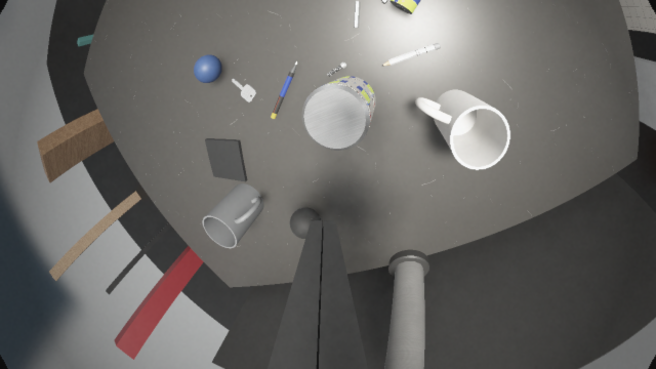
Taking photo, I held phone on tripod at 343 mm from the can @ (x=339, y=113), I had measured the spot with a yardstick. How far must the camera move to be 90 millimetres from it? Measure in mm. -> 253 millimetres
